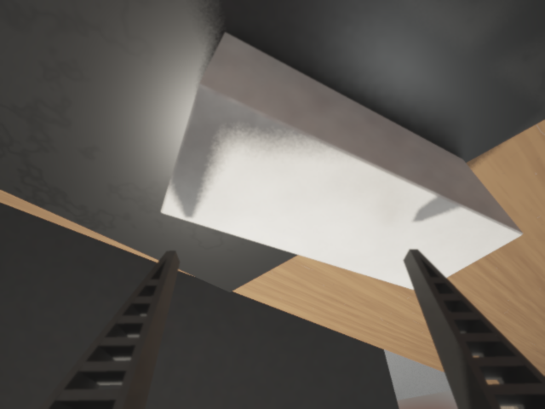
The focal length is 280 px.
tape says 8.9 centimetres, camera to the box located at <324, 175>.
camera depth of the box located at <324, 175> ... 8.9 centimetres
